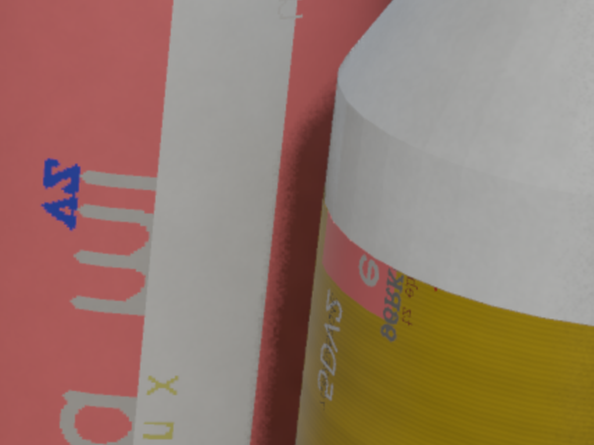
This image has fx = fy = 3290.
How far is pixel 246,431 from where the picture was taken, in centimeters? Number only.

40.8

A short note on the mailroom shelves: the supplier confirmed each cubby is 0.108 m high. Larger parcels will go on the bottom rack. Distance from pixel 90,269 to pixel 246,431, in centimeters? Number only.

3.1

